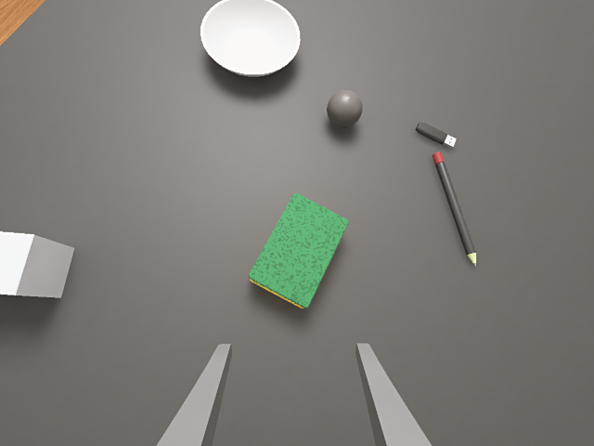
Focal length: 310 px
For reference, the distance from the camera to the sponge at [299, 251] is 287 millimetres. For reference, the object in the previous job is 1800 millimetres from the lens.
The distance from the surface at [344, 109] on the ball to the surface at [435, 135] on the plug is 121 millimetres.
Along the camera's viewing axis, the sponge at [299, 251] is 287 millimetres out.
